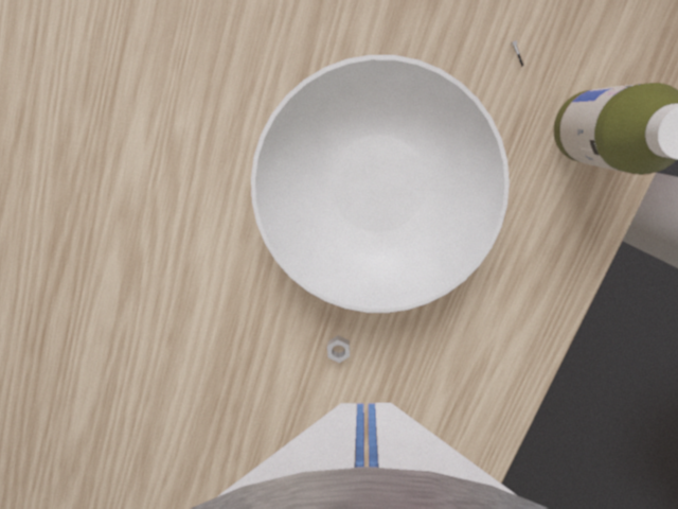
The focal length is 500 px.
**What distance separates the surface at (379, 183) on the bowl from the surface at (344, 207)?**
3.5 cm

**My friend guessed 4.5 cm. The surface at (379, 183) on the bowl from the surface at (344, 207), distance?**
3.5 cm

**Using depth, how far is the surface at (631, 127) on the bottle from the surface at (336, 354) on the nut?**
29.1 cm

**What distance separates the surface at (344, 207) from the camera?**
41.4 cm

